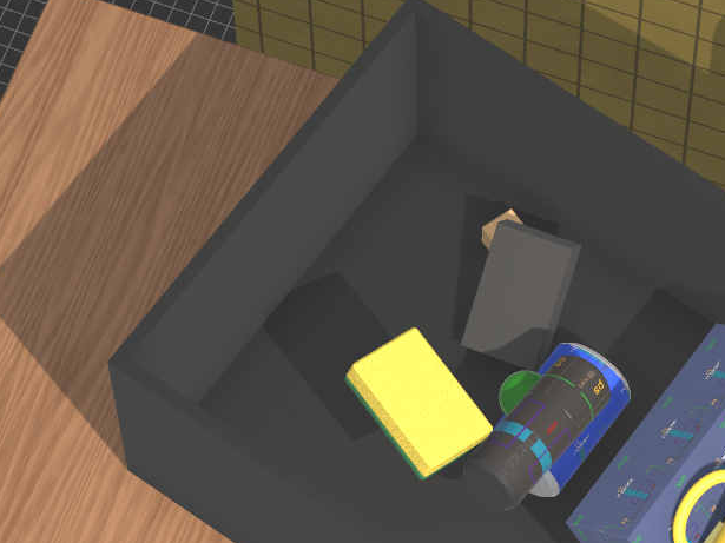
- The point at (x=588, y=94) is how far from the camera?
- The point at (x=588, y=94) sits about 4.26 m away.
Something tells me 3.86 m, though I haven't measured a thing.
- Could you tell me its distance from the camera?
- Roughly 4.26 m from the viewpoint.
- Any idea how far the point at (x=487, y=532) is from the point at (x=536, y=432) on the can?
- The distance is about 0.17 m.
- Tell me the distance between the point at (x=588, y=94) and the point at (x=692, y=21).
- Estimated: 0.24 m.
